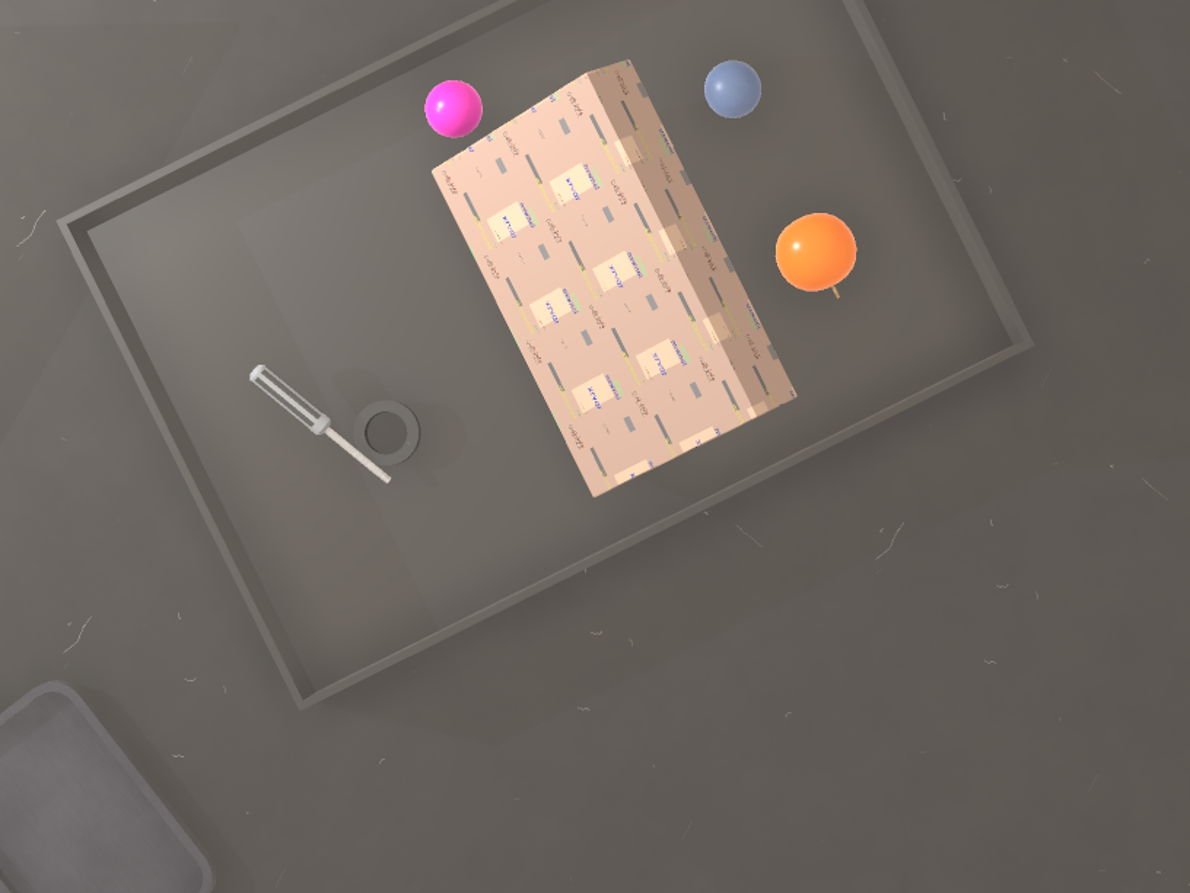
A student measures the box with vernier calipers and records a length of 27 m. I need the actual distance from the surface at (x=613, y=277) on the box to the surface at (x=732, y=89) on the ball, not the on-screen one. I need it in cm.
Around 18 centimeters.
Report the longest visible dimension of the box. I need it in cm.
I think there's been a mix-up: it looks like 27 centimeters, not 27 m.
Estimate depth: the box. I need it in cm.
Around 211 centimeters.
